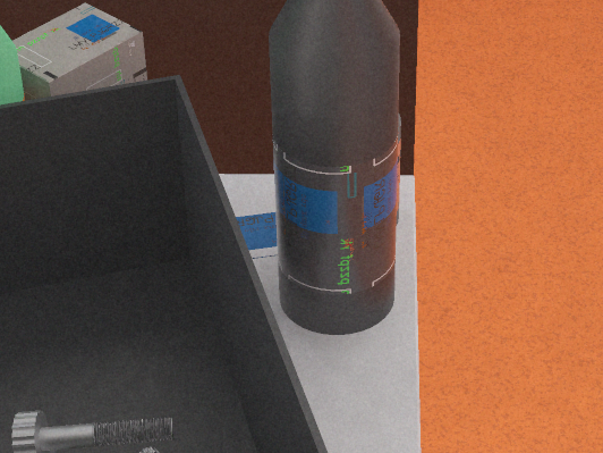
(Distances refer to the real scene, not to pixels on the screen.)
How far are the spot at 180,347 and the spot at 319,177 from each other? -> 7 in
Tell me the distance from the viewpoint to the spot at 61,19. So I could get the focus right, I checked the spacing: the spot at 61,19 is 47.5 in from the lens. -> 47.5 in
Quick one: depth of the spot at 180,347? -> 45.4 in
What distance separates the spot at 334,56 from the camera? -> 40 in
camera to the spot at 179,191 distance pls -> 46.9 in
